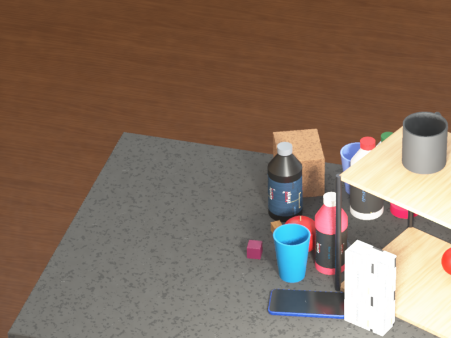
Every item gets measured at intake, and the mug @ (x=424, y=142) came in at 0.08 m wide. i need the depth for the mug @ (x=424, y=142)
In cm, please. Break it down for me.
Actual size ≈ 8.0 cm (given)
Edges: (402, 142), (446, 143)
Apparent size = √((446 − 402)² + (143 − 142)²) = 44 px
Focal length ≈ 2260 px
Depth = focal length × actual size / apparent size = 2260 × 8.0 / 44 = 410.9 cm
